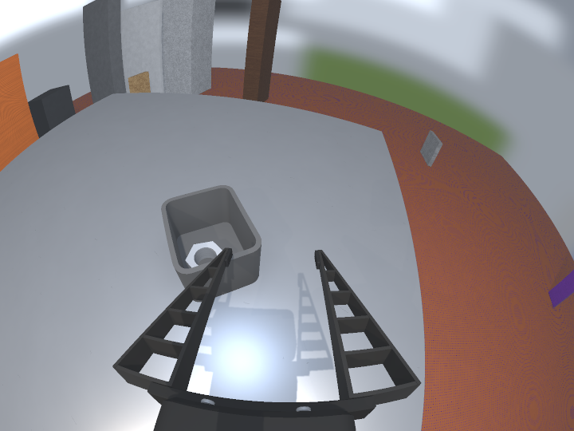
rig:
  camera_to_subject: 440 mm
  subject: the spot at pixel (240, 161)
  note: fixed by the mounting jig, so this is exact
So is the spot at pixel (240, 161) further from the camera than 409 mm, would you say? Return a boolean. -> True
